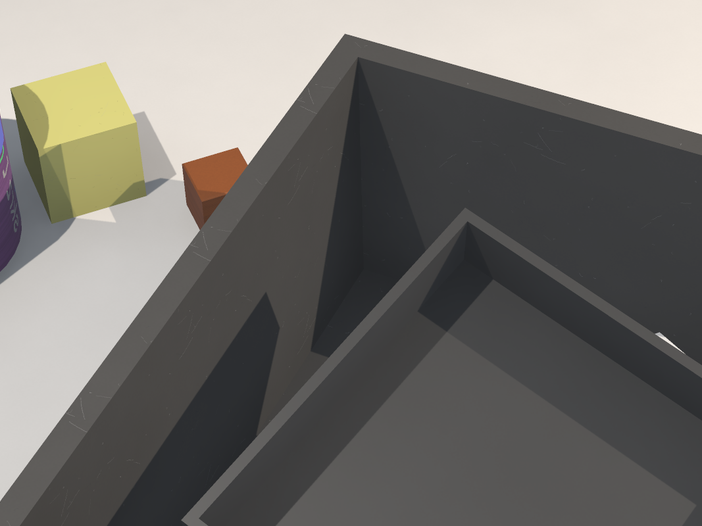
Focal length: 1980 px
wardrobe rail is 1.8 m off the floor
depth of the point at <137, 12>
Approx. 0.973 m
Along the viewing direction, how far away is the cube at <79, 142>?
Approx. 0.845 m
